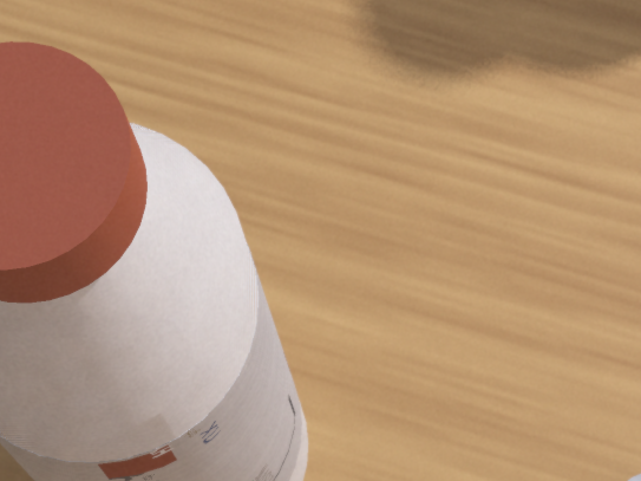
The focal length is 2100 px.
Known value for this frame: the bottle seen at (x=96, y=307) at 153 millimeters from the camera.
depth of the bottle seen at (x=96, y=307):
153 millimeters
